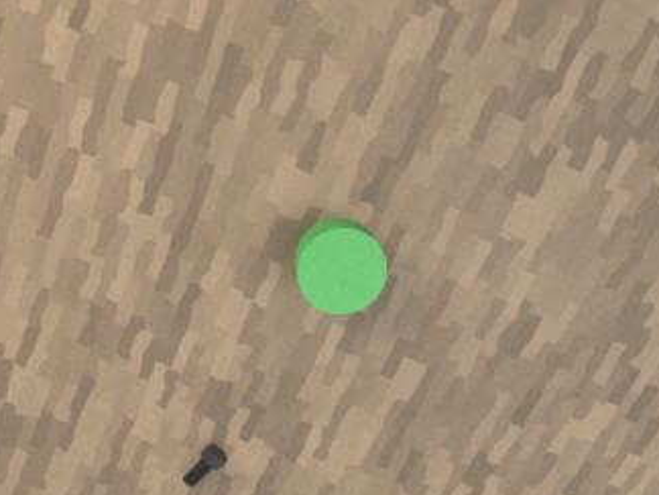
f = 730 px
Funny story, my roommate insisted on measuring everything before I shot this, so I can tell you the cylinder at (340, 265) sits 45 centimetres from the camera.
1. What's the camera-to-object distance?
45 centimetres.
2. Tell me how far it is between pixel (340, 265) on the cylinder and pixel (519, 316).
13 centimetres.
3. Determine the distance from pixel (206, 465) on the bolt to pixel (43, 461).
12 centimetres.
